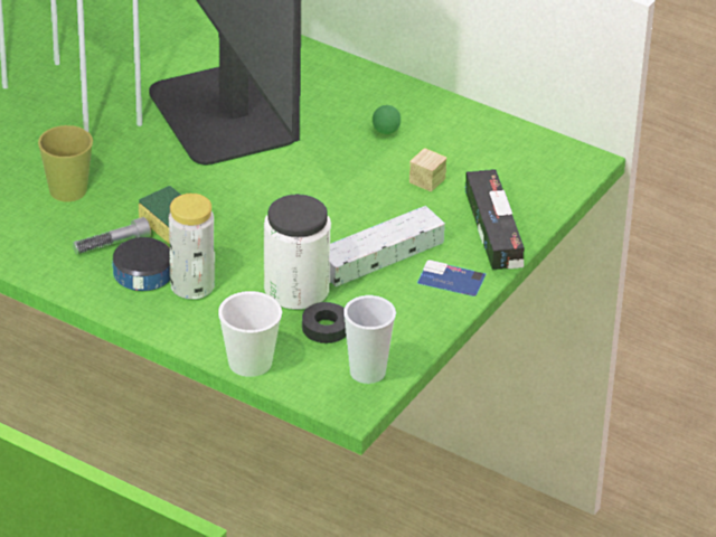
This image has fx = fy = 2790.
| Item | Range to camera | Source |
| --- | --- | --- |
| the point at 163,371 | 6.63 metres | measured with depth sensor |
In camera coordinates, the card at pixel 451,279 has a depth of 5.34 metres.
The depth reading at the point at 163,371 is 6.63 metres.
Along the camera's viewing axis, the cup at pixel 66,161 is 5.42 metres out.
